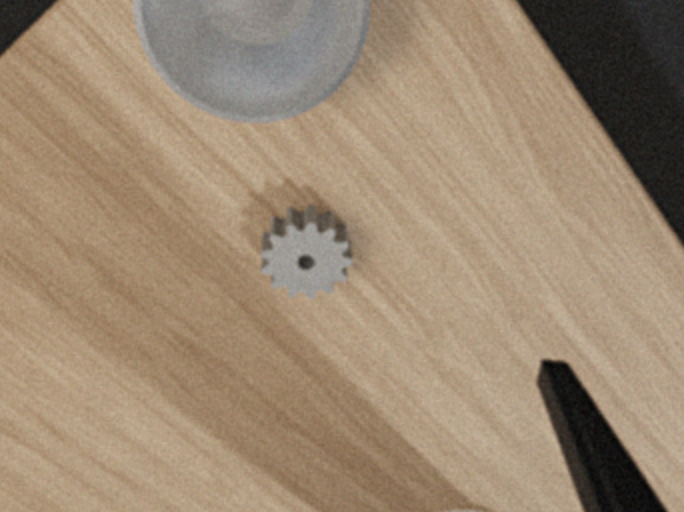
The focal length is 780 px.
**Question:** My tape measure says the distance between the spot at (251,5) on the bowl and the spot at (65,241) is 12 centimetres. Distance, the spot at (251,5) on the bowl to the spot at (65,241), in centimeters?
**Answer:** 12

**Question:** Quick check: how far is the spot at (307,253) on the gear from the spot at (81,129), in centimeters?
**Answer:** 9.3

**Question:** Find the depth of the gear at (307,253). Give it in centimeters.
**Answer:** 29.1

